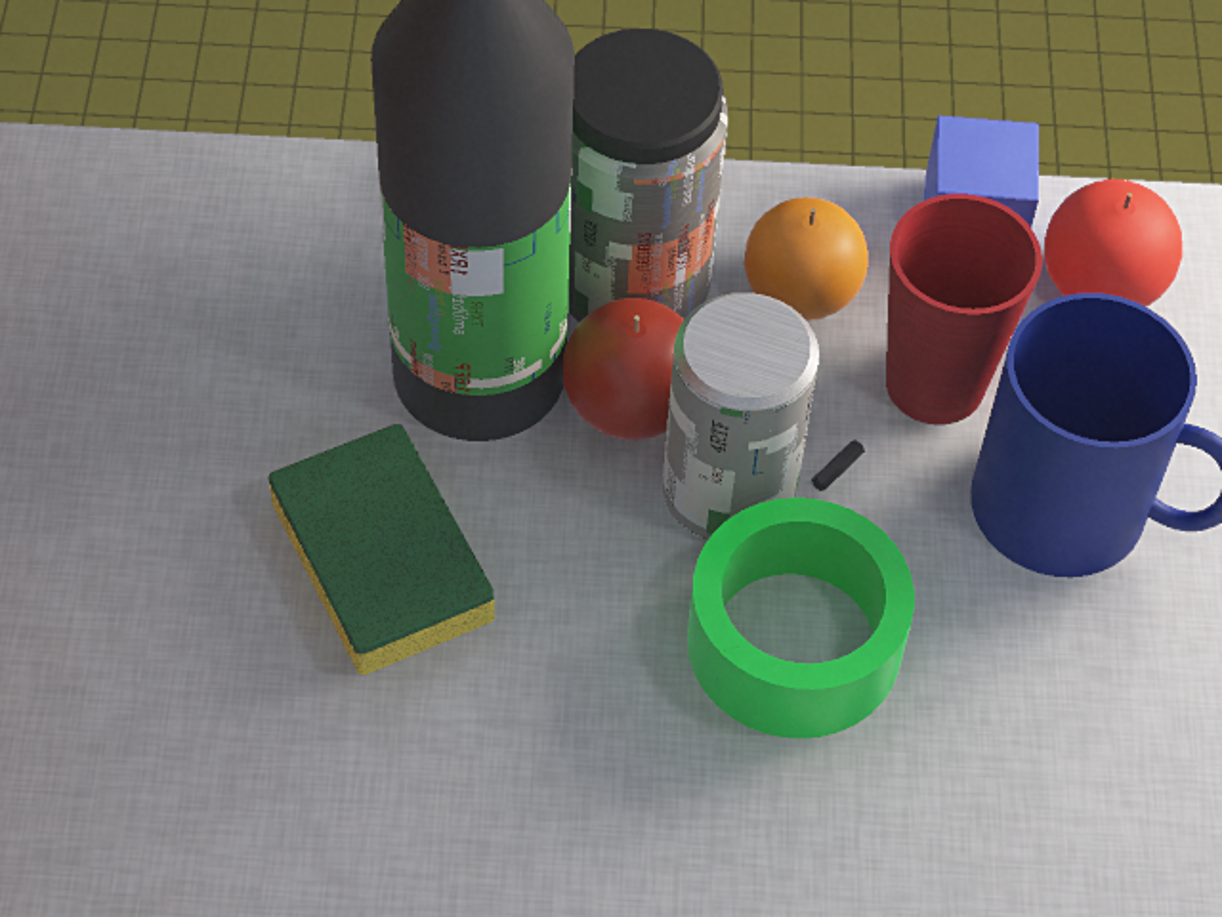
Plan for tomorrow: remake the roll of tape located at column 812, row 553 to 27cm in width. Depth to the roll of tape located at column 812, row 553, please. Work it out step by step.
Physical size ≈ 10.0 cm
Opposite edges: (691, 591), (904, 644)
Size in pixels = √((904 - 691)² + (644 - 591)²) = 219 px
Focal length ≈ 2550 px
Distance = focal length · physical size / size in pixels = 2550 · 10.0 / 219 = 116.4 cm
